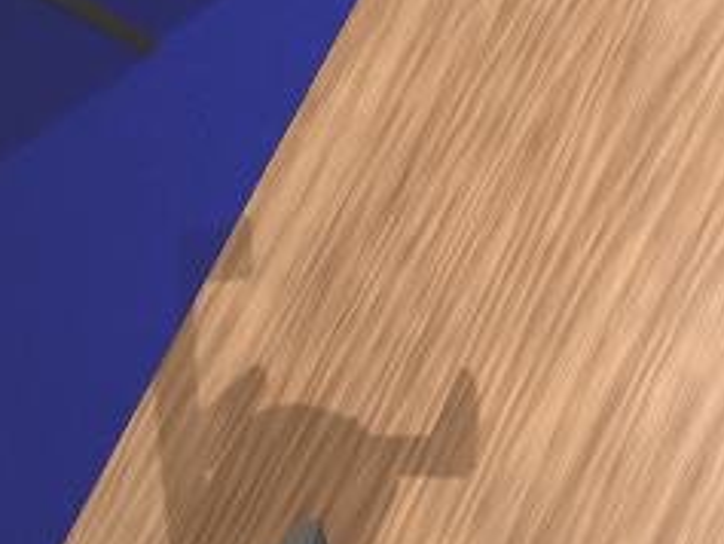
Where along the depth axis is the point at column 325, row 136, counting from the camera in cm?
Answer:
41.2
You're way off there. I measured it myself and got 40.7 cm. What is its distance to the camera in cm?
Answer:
40.7
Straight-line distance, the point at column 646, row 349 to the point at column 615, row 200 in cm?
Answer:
8.1
